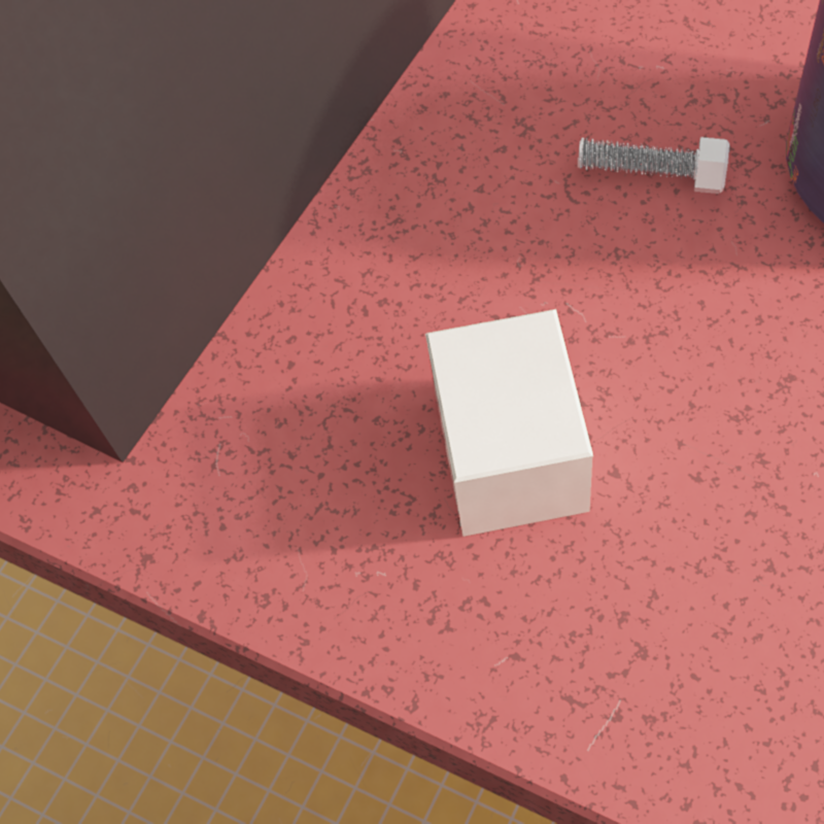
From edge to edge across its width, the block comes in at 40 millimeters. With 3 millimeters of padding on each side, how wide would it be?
46 millimeters
